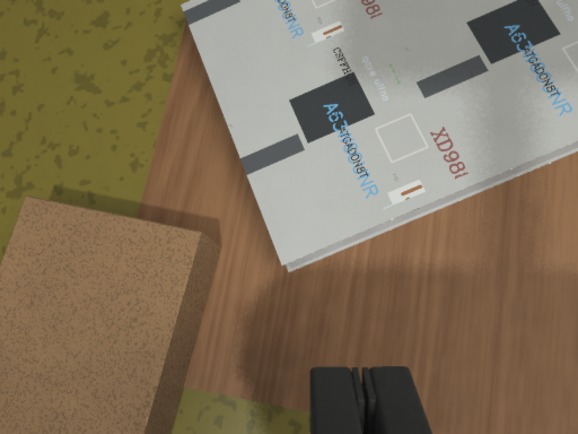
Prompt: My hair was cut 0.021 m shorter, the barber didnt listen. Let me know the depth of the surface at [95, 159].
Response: 0.328 m

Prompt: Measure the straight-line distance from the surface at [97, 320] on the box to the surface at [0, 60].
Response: 0.208 m

